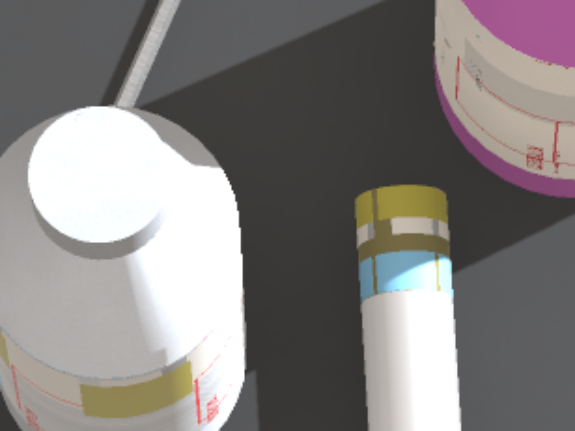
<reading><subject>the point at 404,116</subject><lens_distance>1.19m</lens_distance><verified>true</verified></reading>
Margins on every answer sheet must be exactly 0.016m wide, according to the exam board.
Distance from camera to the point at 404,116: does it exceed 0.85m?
Yes
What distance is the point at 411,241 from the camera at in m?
1.17
